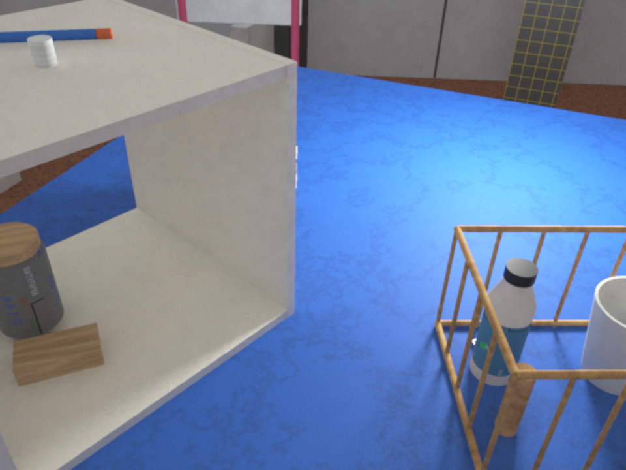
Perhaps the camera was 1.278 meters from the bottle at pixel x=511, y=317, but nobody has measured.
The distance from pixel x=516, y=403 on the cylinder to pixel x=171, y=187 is 0.486 meters.
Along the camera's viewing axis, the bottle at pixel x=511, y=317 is 0.566 meters out.
